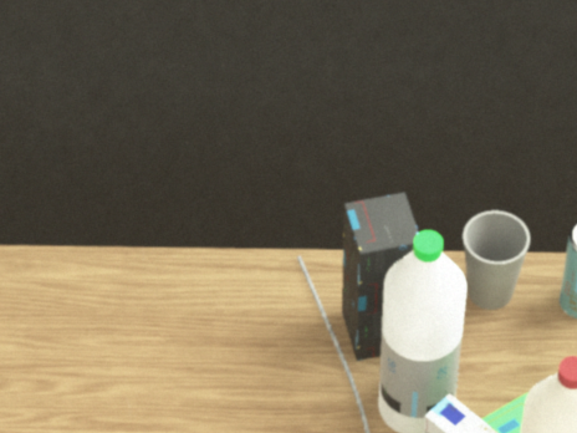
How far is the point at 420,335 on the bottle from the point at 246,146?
About 0.72 m apart.

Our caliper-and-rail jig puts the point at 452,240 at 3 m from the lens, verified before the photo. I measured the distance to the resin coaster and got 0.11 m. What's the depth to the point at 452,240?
That's 3 m.

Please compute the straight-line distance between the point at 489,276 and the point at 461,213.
Straight line: 0.54 m.

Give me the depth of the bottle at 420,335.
The depth is 2.22 m.

